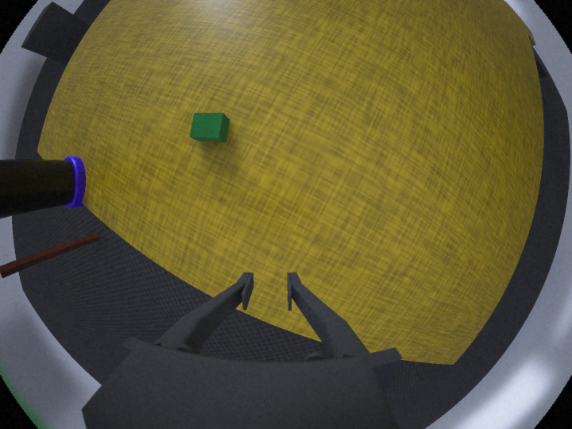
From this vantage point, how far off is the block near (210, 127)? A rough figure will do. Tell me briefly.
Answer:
Roughly 7 inches.
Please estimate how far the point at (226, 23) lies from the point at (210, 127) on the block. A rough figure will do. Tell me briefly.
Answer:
They're about 7 inches apart.
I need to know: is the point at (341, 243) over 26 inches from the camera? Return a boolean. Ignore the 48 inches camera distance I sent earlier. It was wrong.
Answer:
False
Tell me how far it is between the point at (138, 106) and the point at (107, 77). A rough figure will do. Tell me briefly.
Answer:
It comes to 5 inches.
